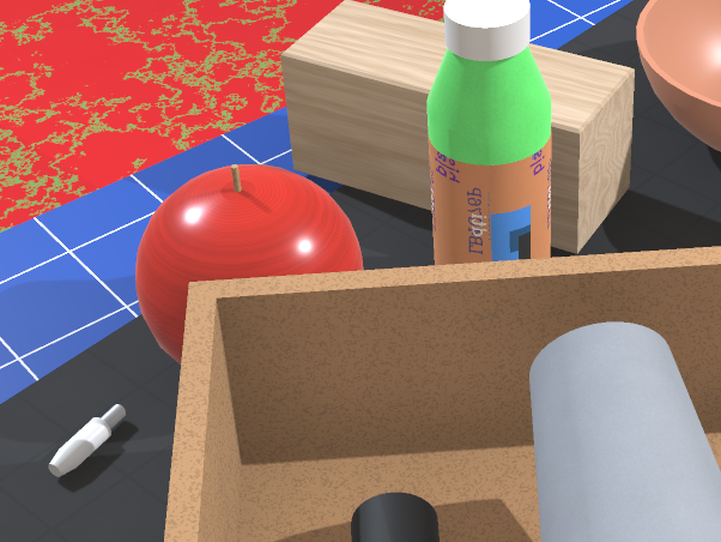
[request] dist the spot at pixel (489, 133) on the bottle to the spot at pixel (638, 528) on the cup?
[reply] 7.1 inches.
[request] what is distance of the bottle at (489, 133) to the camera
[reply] 22.3 inches.
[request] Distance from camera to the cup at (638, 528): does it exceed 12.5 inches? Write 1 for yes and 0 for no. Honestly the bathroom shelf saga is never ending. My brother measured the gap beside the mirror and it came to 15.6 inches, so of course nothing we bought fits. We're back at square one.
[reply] 1.
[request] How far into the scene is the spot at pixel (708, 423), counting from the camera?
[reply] 22.3 inches.
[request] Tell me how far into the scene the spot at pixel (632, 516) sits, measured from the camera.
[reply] 17.2 inches.
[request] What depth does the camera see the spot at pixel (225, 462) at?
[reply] 20.5 inches.
